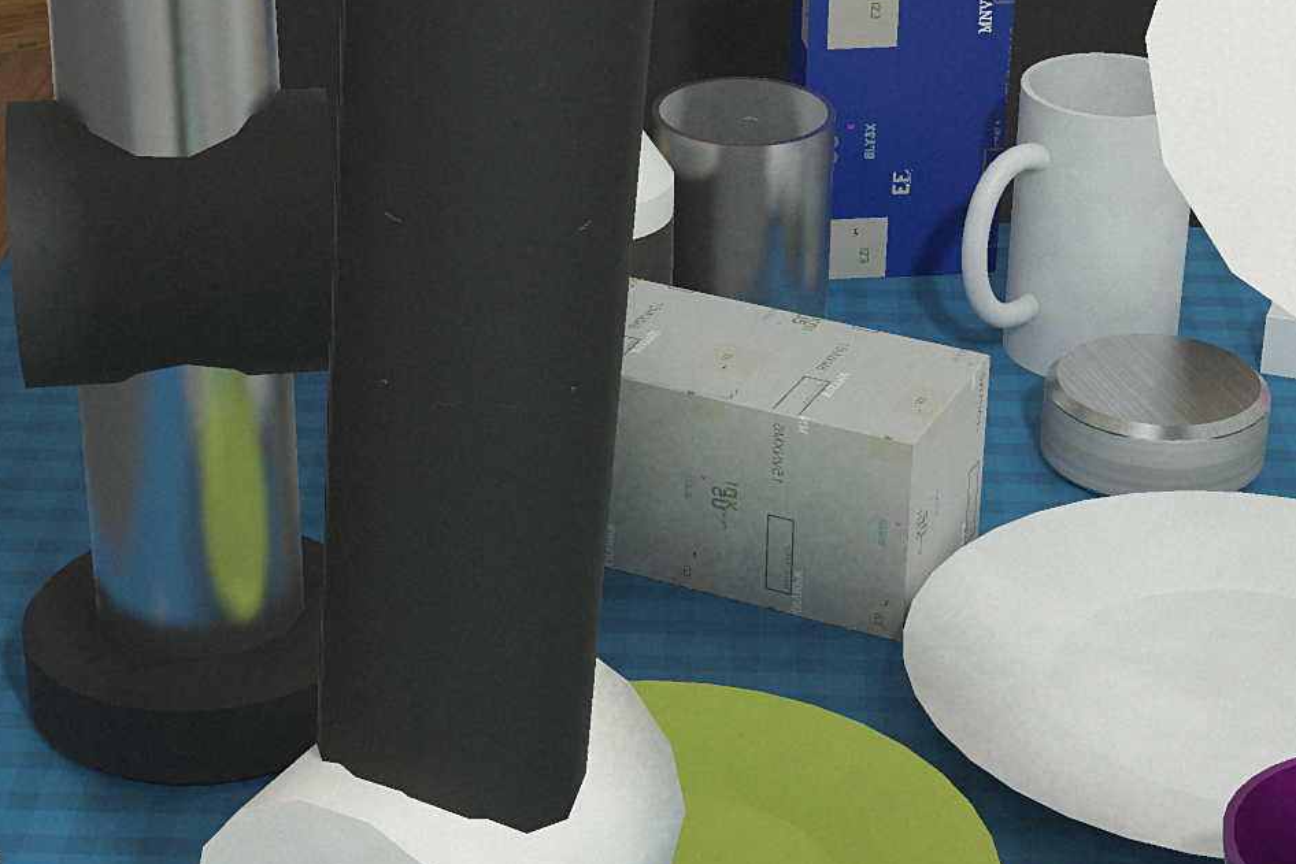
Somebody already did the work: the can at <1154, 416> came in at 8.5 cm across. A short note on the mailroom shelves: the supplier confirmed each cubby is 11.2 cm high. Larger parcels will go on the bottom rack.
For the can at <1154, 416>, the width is 8.5 cm.
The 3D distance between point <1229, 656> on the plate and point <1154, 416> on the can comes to 12.3 cm.
